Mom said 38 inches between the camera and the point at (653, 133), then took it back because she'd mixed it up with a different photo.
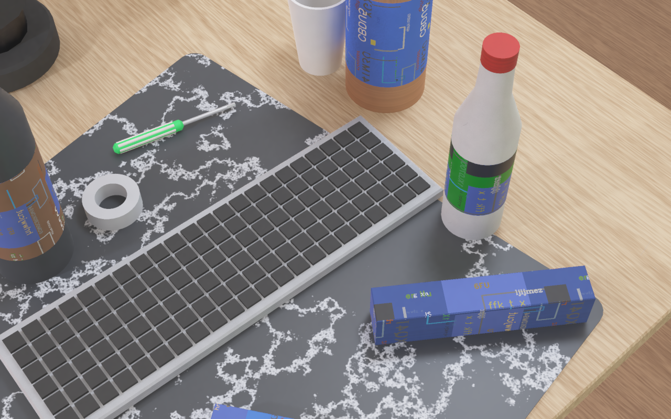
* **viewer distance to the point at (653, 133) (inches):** 41
